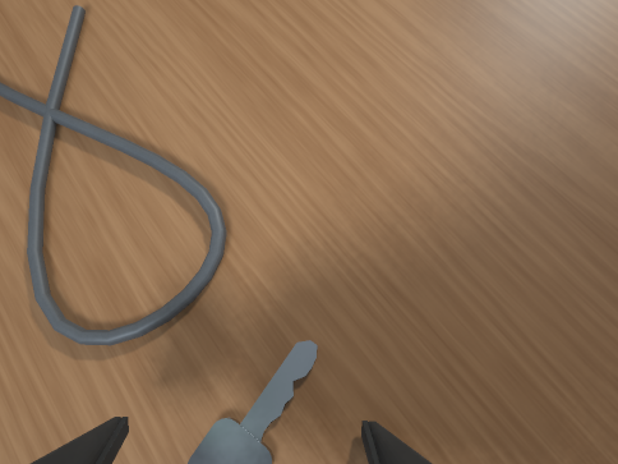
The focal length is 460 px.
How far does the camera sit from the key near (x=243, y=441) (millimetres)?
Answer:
Looks like 136 millimeters.
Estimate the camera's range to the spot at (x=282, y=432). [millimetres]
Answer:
Looks like 139 millimeters.
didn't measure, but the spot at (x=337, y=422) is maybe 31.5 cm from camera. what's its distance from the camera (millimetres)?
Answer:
The camera is 138 millimeters from the spot at (x=337, y=422).
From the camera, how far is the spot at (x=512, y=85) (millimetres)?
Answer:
About 165 millimeters.
